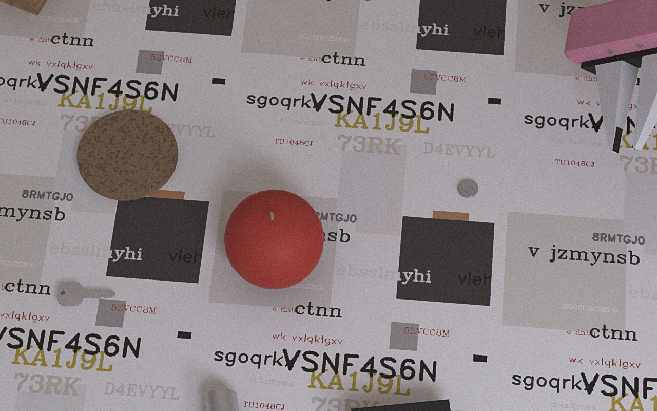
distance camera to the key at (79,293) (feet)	5
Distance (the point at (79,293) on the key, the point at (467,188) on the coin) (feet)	1
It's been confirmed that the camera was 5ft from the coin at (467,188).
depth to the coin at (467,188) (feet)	5
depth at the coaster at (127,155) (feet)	5
